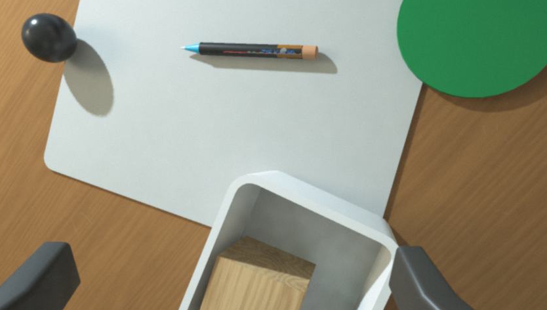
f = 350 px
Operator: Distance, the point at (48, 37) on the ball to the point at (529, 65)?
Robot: 13.6 inches.
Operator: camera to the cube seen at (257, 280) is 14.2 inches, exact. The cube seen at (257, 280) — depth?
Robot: 14.2 inches.
